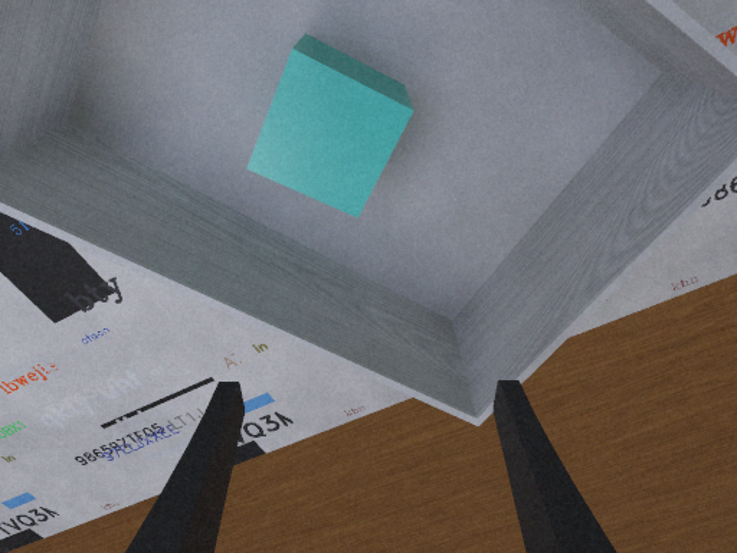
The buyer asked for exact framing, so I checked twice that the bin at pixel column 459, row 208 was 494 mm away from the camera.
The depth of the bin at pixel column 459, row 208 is 494 mm.
